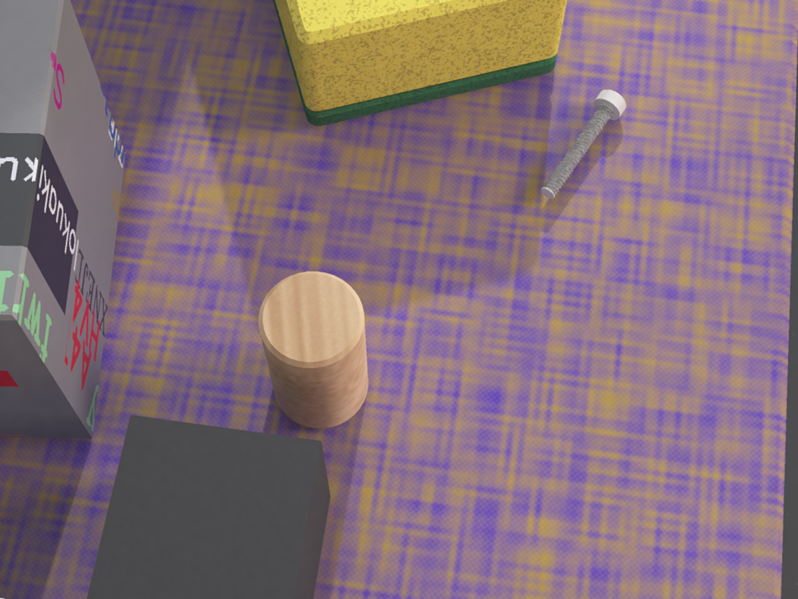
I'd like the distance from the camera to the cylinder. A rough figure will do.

approximately 28 cm

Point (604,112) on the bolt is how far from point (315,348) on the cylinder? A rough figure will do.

approximately 11 cm

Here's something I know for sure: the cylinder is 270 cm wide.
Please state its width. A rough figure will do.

It looks closer to 2 cm, so I'd double-check that 270 cm.

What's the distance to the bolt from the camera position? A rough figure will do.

approximately 34 cm

